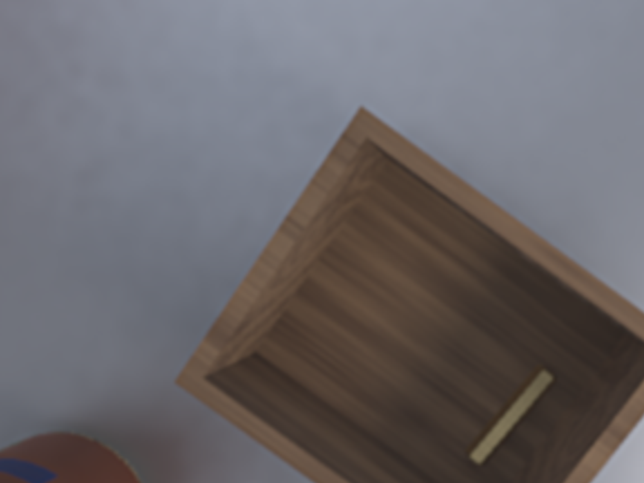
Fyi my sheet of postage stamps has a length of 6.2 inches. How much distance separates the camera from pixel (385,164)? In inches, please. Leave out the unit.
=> 11.7
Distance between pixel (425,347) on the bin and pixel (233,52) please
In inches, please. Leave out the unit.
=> 5.3
